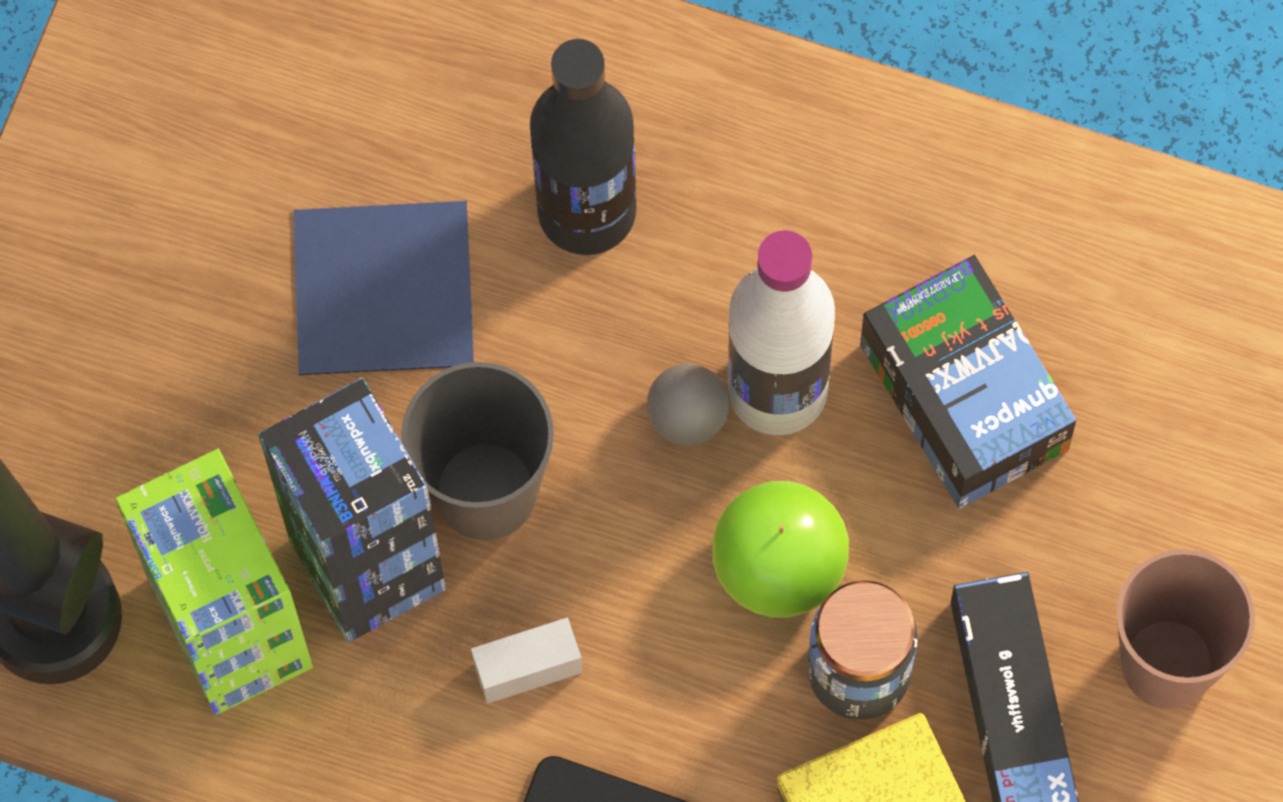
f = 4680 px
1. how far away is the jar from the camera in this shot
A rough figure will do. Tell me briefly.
Seen from the camera, the jar lies at a depth of 9 feet.
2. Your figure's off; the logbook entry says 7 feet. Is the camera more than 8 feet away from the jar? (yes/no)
no
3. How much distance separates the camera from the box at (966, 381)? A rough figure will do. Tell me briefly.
The camera sees the box at (966, 381) at a depth of 7 feet.
